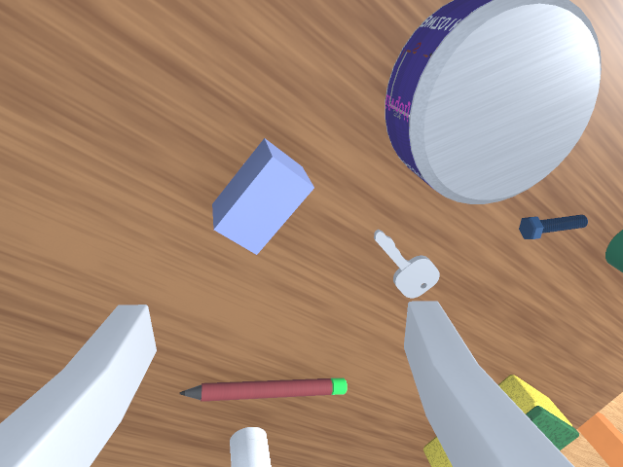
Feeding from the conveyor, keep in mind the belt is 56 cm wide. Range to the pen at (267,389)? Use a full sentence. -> The depth of the pen at (267,389) is 25.3 cm.
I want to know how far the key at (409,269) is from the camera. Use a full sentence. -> Seen from the camera, the key at (409,269) lies at a depth of 23.9 cm.
